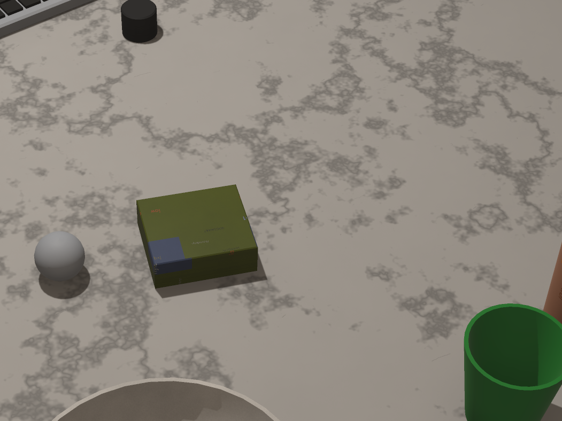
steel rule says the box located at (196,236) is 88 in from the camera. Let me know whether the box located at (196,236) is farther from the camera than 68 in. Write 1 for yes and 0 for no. 1
